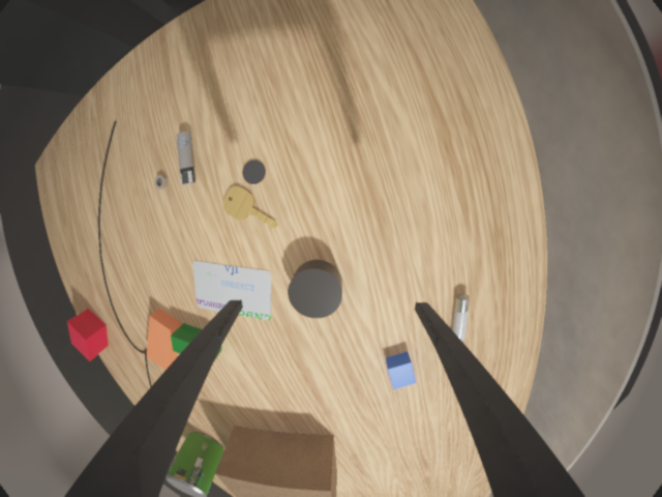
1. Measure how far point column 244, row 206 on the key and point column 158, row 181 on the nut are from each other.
Taking depth into account, point column 244, row 206 on the key and point column 158, row 181 on the nut are 10.4 cm apart.
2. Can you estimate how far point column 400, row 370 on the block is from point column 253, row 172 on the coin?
From point column 253, row 172 on the coin to point column 400, row 370 on the block it is 23.7 cm.
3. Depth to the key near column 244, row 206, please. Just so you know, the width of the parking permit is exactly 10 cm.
The distance between the lens and the key near column 244, row 206 is 21.2 cm.
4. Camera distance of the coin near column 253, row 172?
The depth of the coin near column 253, row 172 is 20.6 cm.
